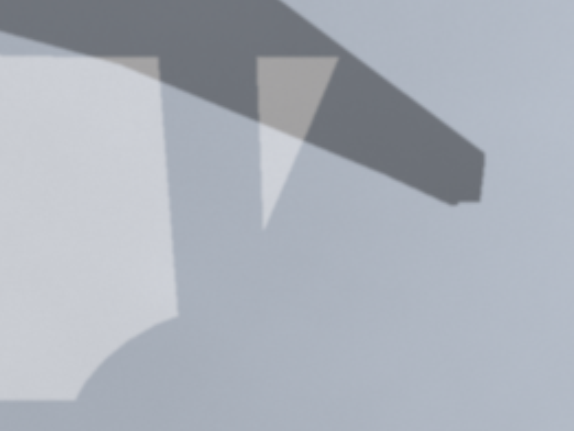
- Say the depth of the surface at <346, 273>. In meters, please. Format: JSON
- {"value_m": 0.166}
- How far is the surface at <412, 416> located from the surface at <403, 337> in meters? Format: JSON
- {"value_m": 0.018}
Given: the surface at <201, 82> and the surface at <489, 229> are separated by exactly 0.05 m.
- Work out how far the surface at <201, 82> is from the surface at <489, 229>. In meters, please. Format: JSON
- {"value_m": 0.05}
